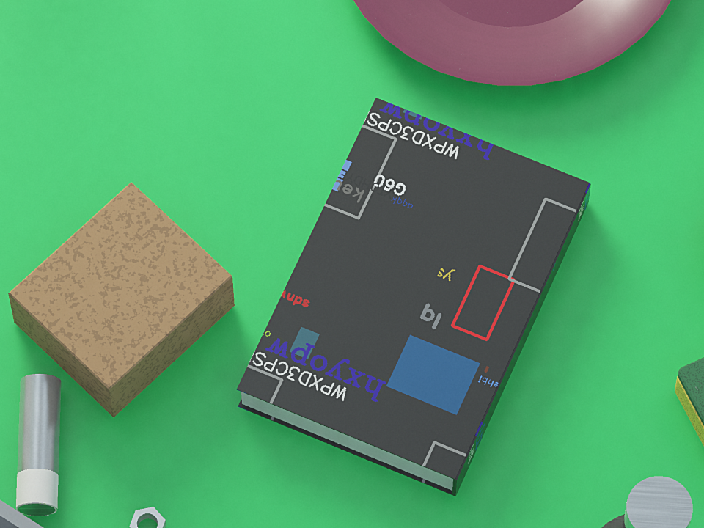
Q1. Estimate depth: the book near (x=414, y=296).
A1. Approximately 216 centimetres.

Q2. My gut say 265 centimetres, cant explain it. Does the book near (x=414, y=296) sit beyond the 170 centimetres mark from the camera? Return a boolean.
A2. True

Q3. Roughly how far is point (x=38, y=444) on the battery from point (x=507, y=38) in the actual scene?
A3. Approximately 34 centimetres.

